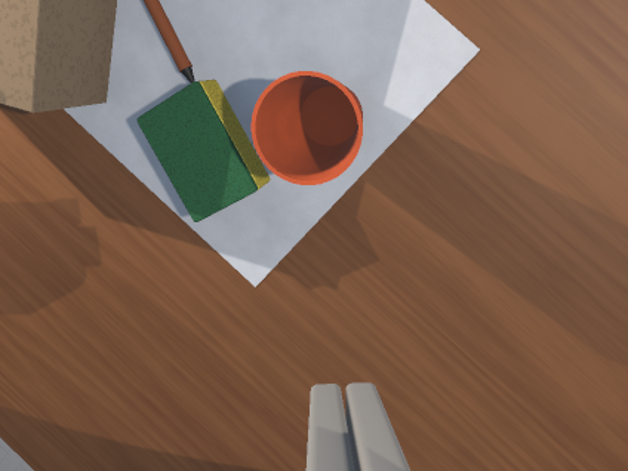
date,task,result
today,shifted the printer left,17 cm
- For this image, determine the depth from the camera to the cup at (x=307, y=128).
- roughly 43.7 cm
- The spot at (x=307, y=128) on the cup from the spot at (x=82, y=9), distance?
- roughly 19.9 cm
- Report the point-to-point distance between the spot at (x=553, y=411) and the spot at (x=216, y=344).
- roughly 29.7 cm
